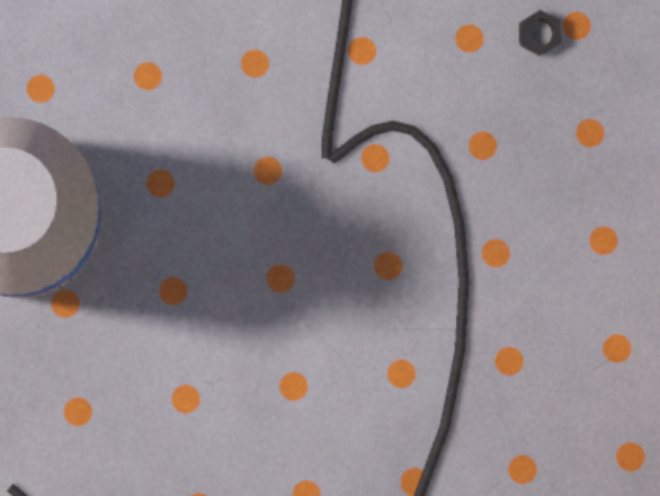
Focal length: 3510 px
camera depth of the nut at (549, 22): 1.143 meters
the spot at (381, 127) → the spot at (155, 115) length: 0.073 meters
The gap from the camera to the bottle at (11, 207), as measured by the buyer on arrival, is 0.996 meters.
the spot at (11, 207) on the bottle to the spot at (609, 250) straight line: 0.237 meters
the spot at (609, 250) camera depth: 1.149 meters
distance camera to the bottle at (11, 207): 0.996 meters
